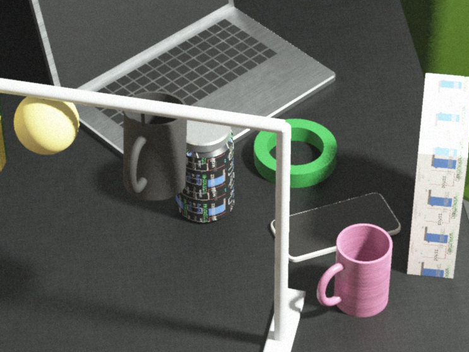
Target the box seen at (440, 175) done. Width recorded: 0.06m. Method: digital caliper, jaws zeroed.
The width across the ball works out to 0.07m.
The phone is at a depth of 2.22m.
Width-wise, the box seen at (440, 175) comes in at 0.06m.
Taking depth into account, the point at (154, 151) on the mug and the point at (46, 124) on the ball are 0.13m apart.
